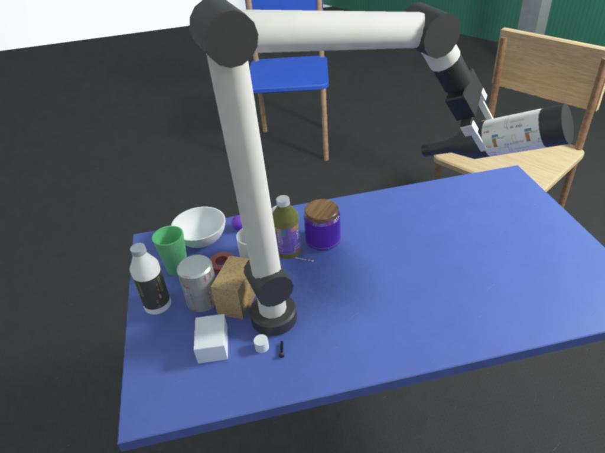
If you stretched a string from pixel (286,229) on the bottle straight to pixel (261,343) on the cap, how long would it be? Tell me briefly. roughly 28.5 centimetres
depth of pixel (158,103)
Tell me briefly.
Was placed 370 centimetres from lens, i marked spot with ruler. Depth: 370 centimetres.
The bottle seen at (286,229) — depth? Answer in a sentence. The camera is 118.2 centimetres from the bottle seen at (286,229).
